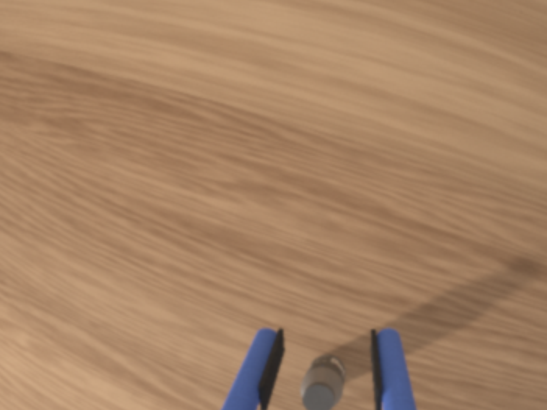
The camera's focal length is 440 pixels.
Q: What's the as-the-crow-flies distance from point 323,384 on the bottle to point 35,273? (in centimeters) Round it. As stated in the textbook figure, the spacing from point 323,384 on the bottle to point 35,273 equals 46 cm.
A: 46 cm
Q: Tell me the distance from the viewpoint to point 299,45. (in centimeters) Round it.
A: 33 cm
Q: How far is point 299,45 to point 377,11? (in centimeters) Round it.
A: 10 cm
